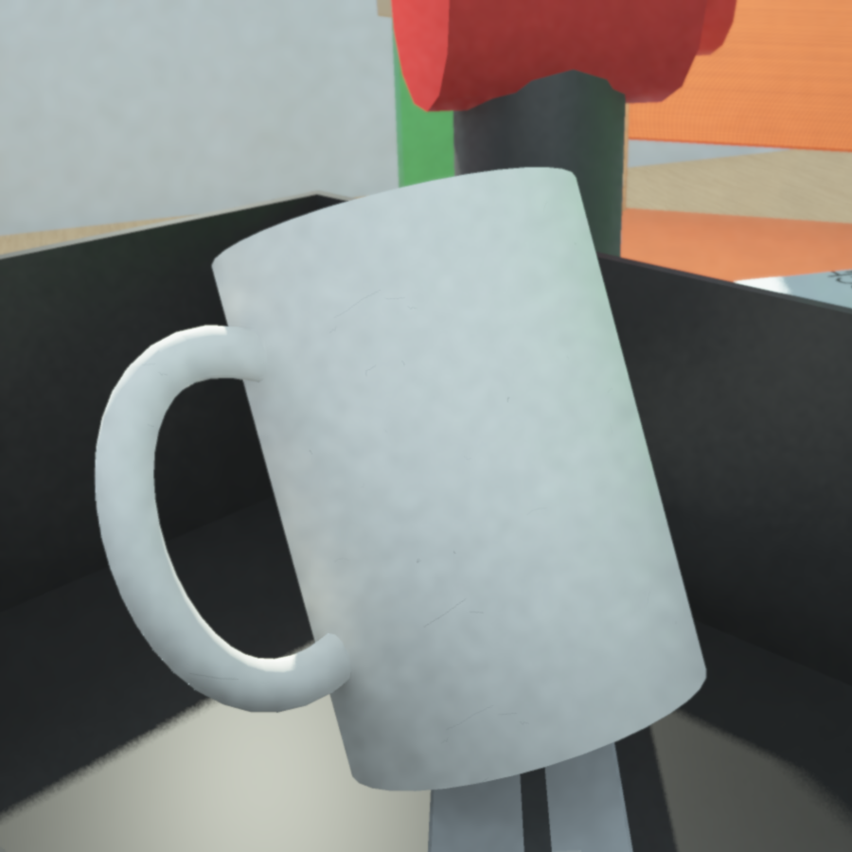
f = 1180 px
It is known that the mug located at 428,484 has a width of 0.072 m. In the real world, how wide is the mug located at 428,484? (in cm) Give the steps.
Actual size ~ 7.2 cm (your figure)
No estimate is needed, so the answer is 7.2 cm.
